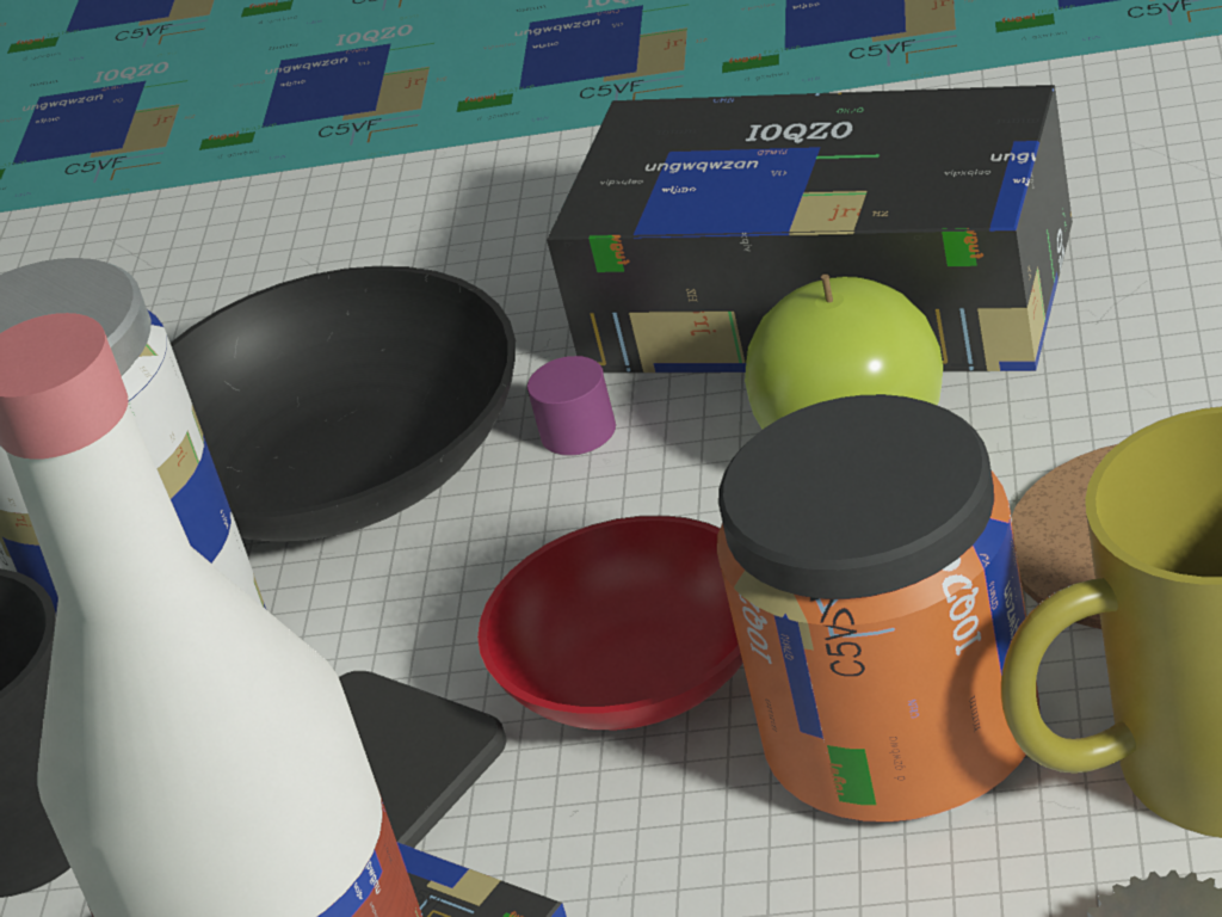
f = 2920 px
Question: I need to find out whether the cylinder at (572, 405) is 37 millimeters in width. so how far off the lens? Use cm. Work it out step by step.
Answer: True span ≈ 2.8 cm
Edge pixels: (535, 415), (609, 396)
Span in the image = √((609 − 535)² + (415 − 396)²) = 76 px
Depth = focal length × true span / span in the image = 2920 × 2.8 / 76 = 107.6 cm
